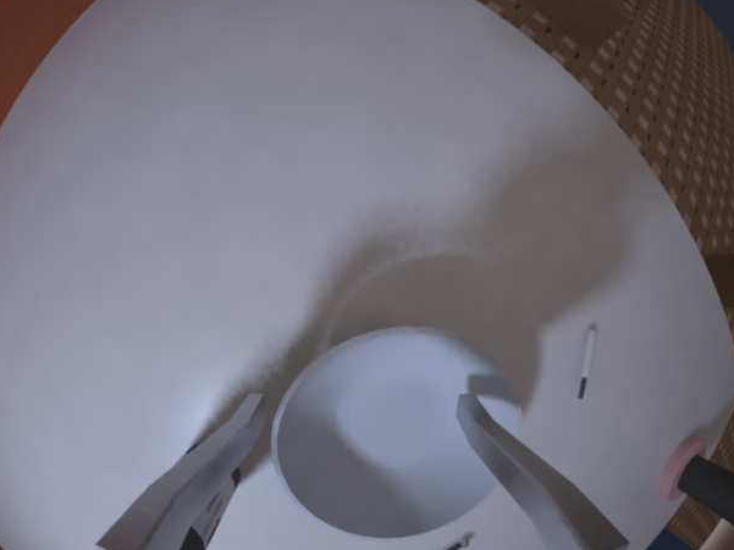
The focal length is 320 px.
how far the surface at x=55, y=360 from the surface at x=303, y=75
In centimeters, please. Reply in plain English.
The distance is about 29.8 centimetres.
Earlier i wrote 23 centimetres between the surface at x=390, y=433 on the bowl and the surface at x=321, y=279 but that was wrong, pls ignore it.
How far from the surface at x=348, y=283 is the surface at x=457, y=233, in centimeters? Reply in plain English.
The distance is about 7.3 centimetres.
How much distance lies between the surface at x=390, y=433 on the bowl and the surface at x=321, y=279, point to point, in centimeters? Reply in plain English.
Roughly 10.4 centimetres.
